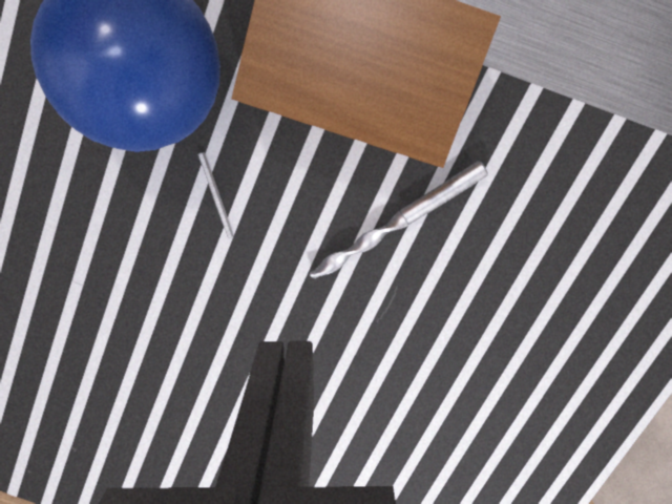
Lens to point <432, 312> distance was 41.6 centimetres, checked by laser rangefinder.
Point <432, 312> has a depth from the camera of 41.6 centimetres.
